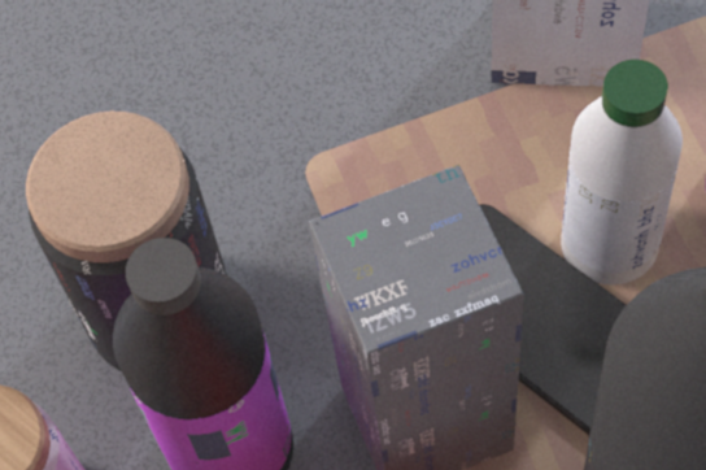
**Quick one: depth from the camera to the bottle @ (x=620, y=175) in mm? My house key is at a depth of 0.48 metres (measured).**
763

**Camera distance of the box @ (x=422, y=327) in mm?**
657

